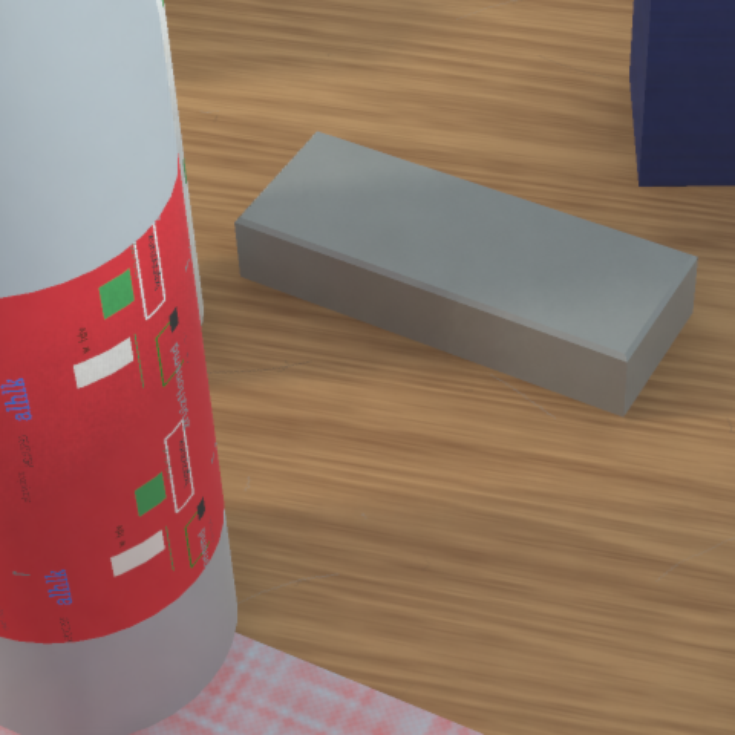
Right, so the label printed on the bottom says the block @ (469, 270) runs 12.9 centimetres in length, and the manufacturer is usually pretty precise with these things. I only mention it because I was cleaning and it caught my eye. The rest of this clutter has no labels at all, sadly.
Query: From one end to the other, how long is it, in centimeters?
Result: 12.9
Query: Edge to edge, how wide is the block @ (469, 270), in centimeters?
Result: 5.2
